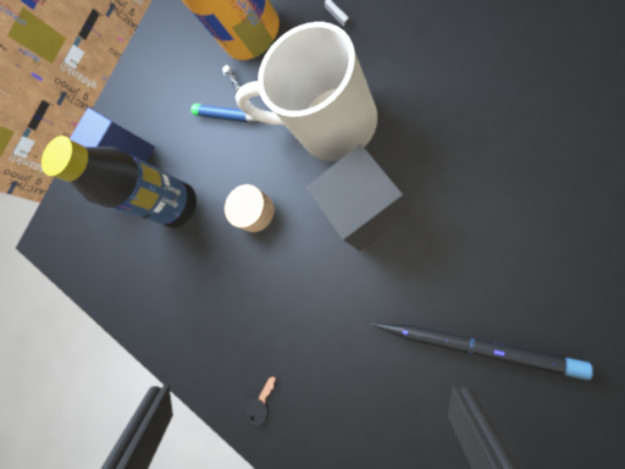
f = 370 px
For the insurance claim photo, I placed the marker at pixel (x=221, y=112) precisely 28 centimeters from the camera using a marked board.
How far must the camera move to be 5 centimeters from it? 23 centimeters
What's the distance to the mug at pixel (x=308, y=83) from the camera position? 24.3 centimeters
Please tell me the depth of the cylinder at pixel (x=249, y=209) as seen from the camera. 24.4 centimeters
